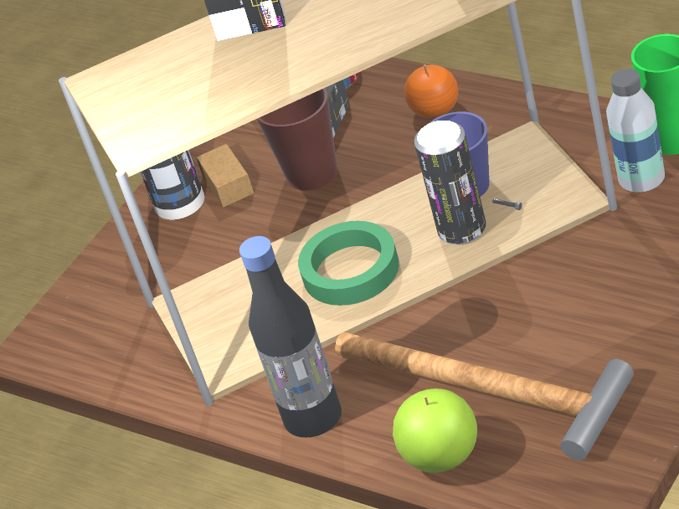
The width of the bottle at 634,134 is 5 cm.
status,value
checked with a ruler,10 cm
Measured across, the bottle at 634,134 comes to 10 cm.
